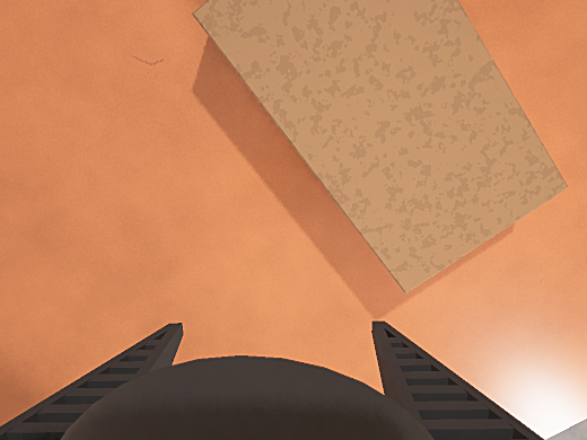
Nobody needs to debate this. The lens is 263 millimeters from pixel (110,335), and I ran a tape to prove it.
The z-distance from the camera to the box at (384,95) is 184 millimeters.
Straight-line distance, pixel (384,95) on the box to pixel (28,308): 214 millimeters.
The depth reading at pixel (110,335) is 263 millimeters.
